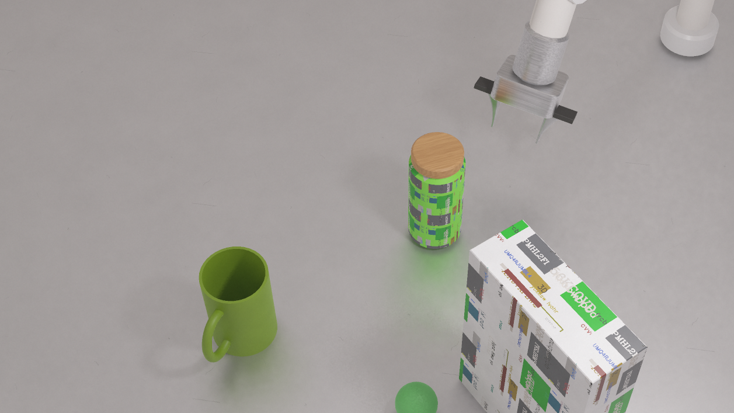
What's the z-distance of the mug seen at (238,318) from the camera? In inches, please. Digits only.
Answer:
42.8
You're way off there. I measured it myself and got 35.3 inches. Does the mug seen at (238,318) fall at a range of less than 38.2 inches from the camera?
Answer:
yes
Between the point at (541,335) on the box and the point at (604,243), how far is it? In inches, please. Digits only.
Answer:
11.5
